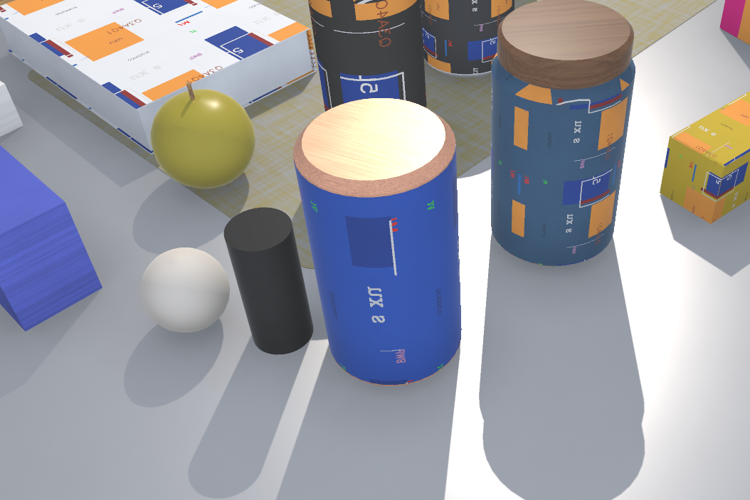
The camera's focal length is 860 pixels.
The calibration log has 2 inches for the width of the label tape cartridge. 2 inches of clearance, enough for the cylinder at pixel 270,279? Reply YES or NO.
YES.
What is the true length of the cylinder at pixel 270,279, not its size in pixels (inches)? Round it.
Estimated 3 inches.
